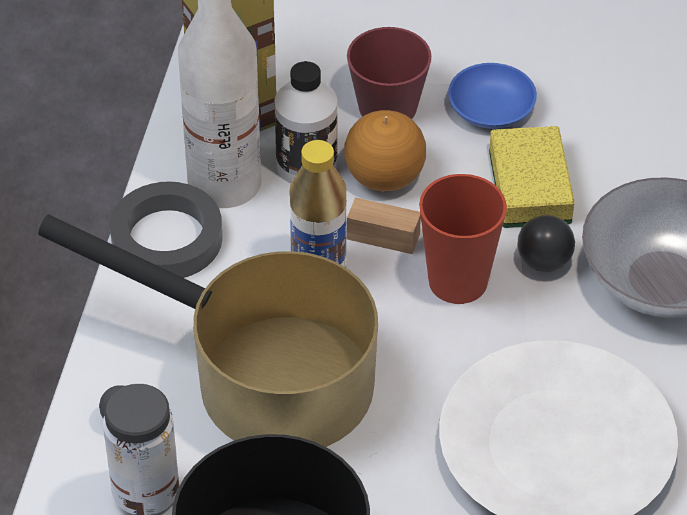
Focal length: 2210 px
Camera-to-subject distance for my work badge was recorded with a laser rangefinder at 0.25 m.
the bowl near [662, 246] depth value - 2.21 m.
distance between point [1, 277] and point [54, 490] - 1.29 m.
